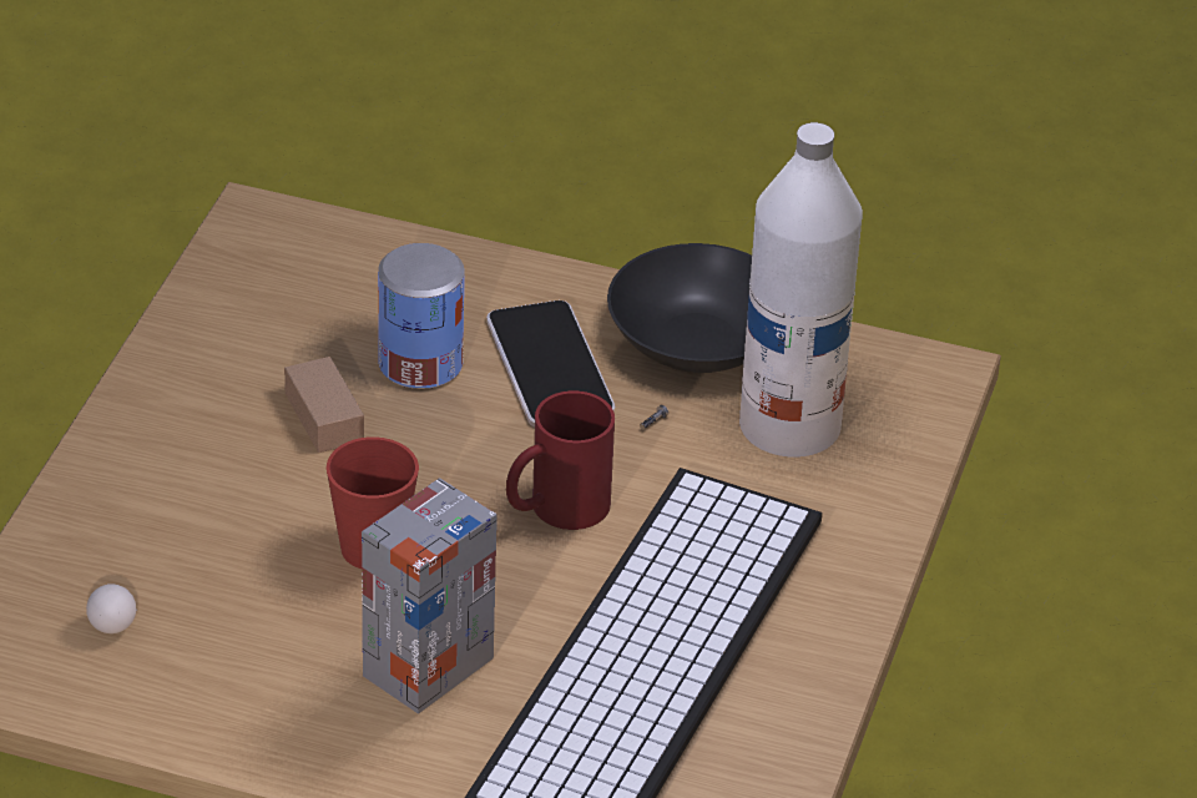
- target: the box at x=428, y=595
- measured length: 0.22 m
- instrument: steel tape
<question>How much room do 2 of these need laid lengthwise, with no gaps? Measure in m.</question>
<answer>0.44 m</answer>
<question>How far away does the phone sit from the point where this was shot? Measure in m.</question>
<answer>4.16 m</answer>
